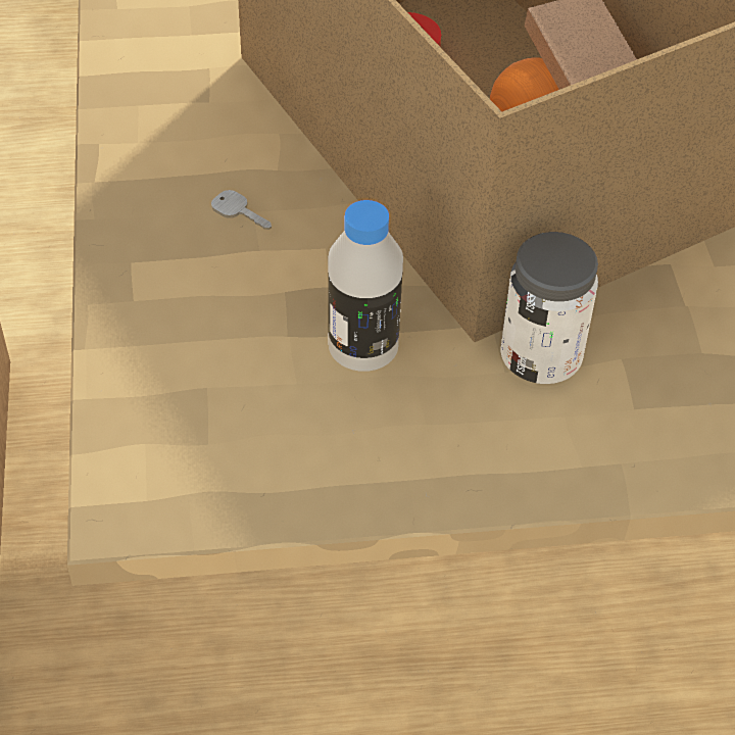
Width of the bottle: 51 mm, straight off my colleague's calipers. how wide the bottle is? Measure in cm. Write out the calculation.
Physical size ≈ 5.1 cm (from the question)
So the width is 5.1 cm.
